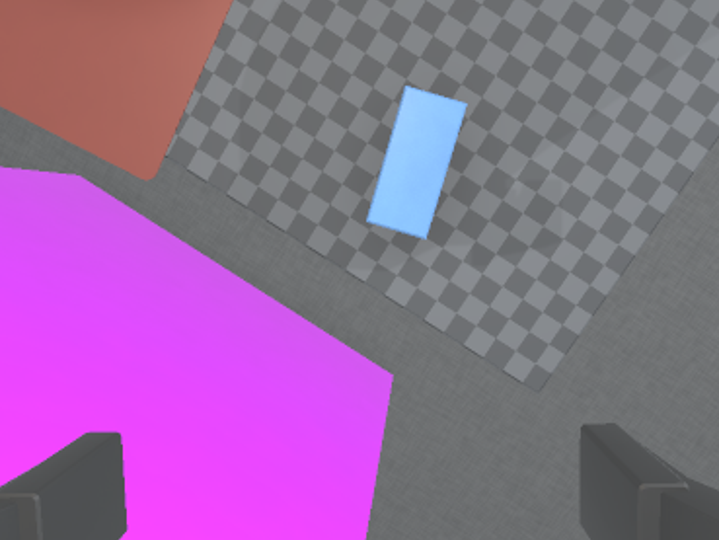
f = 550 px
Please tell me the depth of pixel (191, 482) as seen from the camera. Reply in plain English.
Pixel (191, 482) sits 601 mm from the camera.
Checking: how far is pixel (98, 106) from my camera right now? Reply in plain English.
The z-distance from the camera to pixel (98, 106) is 424 mm.
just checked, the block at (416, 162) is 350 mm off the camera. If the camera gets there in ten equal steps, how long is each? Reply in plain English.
Going by the figure you gave, it's 35 mm.
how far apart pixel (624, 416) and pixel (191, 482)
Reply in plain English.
Measured point to point, pixel (624, 416) and pixel (191, 482) are 1109 mm apart.
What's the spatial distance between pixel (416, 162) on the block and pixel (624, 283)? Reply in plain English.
The vector from pixel (416, 162) on the block to pixel (624, 283) has a length of 1120 mm.
